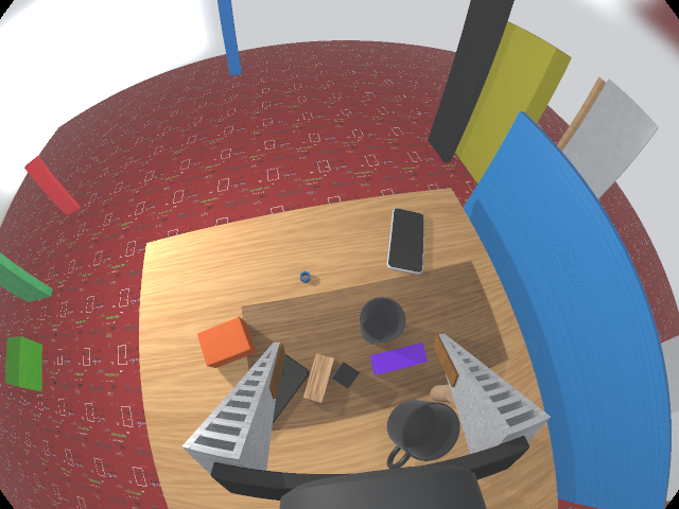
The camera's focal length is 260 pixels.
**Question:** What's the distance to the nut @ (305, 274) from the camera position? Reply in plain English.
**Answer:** The nut @ (305, 274) sits 19.4 in from the camera.

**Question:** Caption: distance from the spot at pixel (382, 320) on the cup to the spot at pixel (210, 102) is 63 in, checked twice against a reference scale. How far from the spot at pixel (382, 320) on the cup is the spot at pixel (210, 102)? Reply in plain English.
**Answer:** A straight line from the spot at pixel (382, 320) on the cup to the spot at pixel (210, 102) would be 63 in long.

